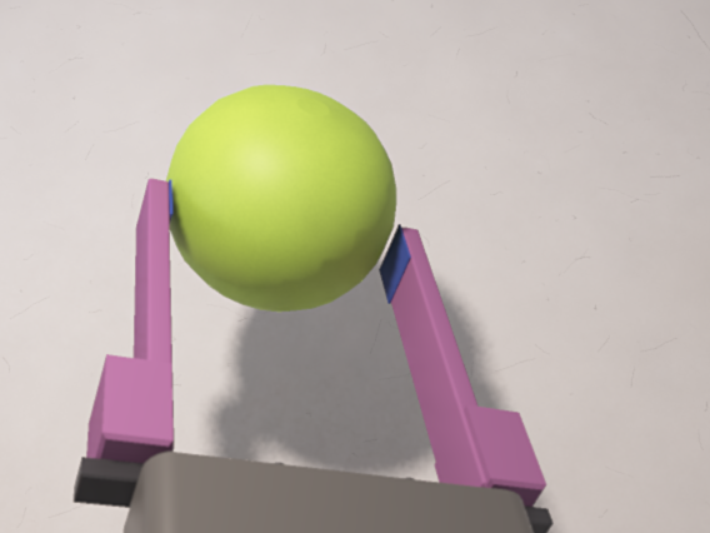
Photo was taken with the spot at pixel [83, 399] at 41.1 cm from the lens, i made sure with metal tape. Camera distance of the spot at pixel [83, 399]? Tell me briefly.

The spot at pixel [83, 399] is at a depth of 41.1 cm.

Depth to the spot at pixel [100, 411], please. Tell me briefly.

The camera is separated from the spot at pixel [100, 411] by 23.2 cm.

